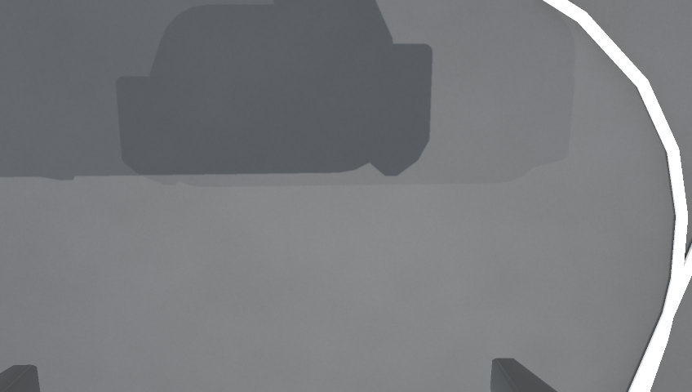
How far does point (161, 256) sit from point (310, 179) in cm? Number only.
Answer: 5.4
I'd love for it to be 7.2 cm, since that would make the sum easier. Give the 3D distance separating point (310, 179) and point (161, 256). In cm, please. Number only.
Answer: 5.4
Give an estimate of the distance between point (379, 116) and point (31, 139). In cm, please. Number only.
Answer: 10.5
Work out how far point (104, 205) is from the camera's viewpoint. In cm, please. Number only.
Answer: 20.6
